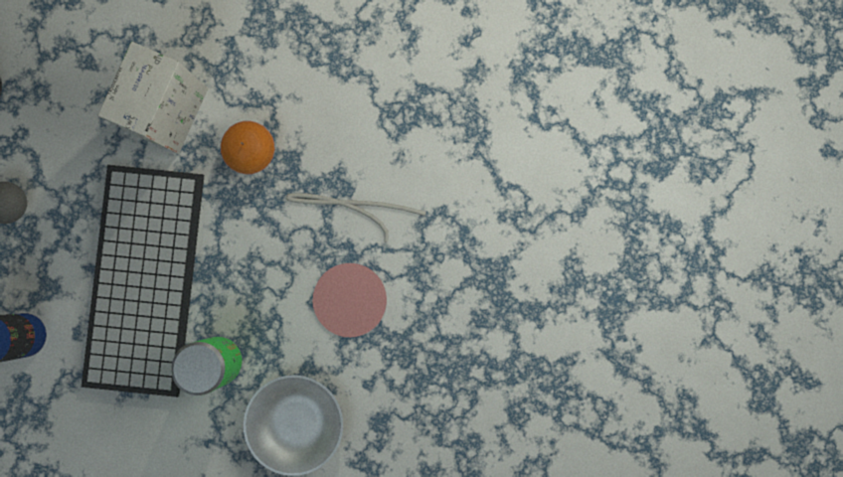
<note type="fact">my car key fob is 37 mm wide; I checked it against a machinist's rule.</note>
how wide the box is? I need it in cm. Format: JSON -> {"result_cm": 10}
